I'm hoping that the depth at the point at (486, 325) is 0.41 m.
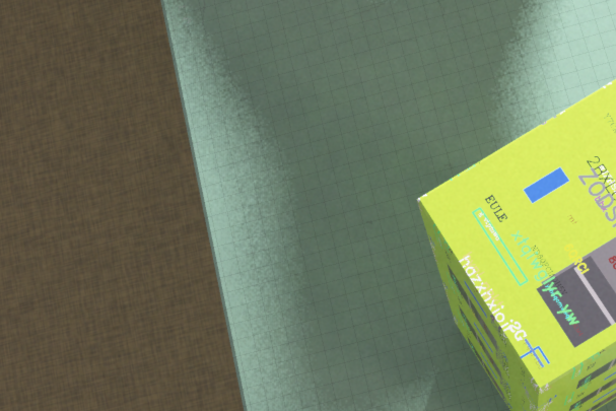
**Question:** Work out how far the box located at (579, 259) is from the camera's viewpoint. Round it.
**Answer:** around 0.32 m

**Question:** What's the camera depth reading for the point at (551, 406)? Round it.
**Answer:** around 0.37 m

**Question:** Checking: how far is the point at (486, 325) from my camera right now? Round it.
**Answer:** around 0.35 m

